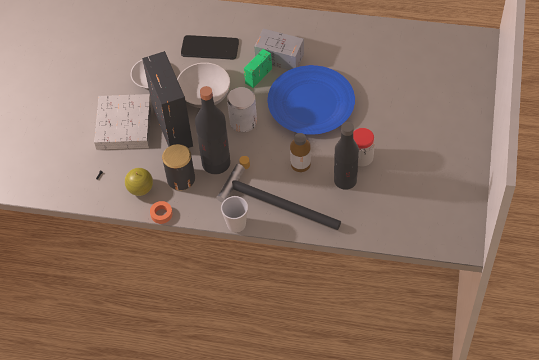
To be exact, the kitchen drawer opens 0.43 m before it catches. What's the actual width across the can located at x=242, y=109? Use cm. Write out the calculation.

Distance from the camera: about 273.9 cm
Edge pixels: (228, 110), (256, 108)
Size in pixels = sqrt((256 - 228)^2 + (110 - 108)^2) = 28 px
Focal length: about 1040 px
Actual size = distance from the camera * size in pixels / focal length = 273.9 * 28 / 1040 = 7.4 cm
